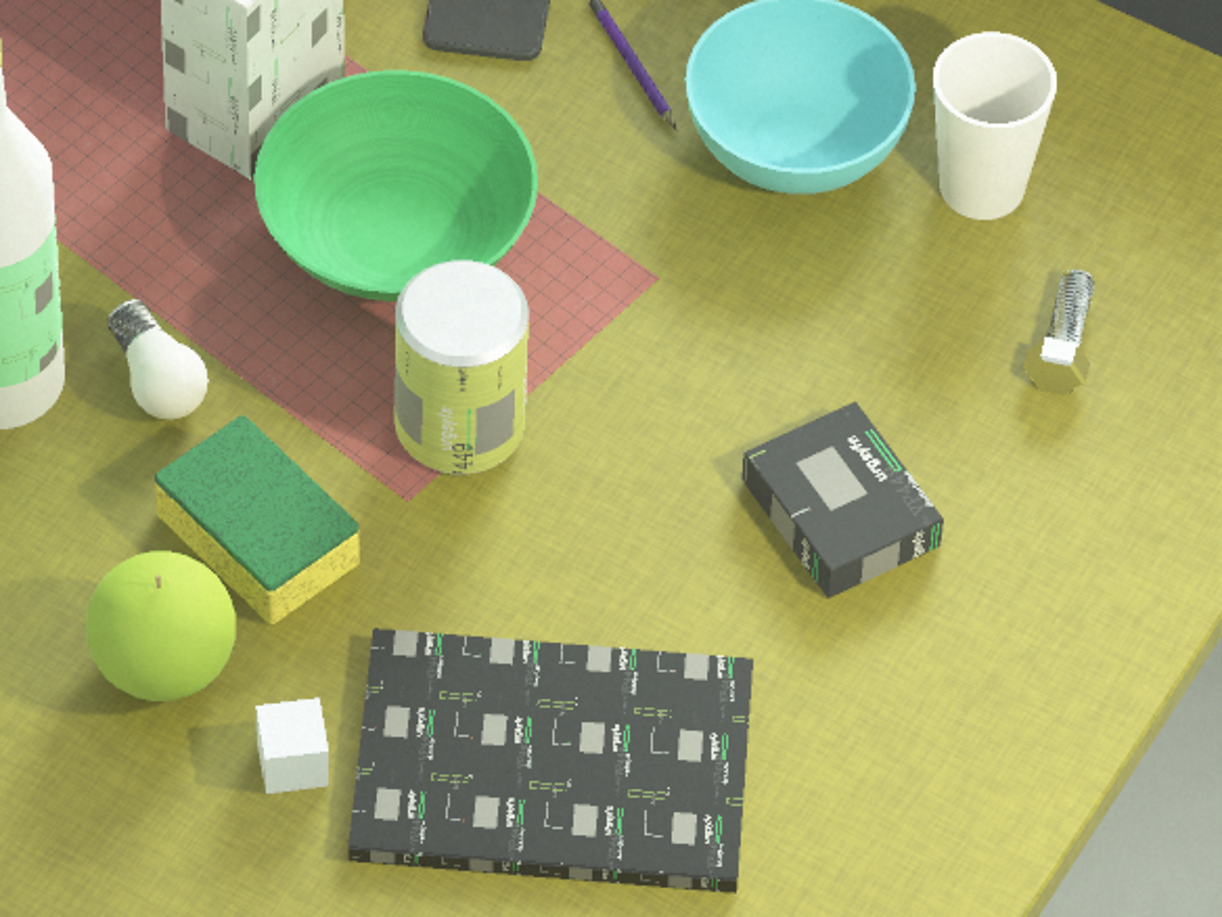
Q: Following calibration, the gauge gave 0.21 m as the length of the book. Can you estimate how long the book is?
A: 0.21 m
